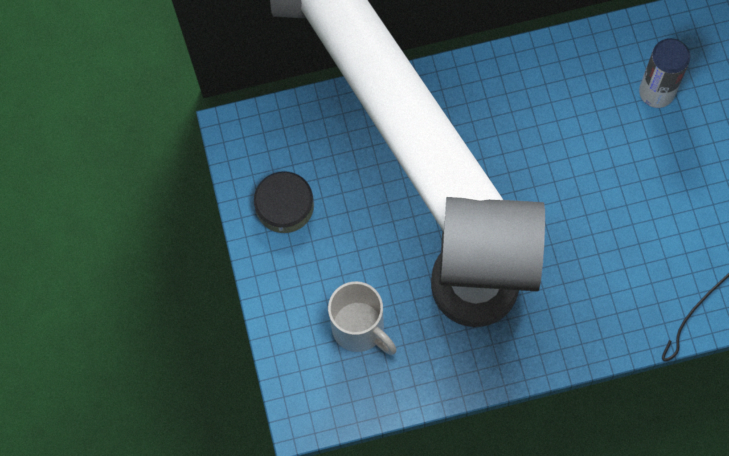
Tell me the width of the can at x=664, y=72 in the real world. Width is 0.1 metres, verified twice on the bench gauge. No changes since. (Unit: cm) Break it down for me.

Physical size ≈ 10.0 cm (from the question)
There's nothing to calculate: the width is 10.0 cm.
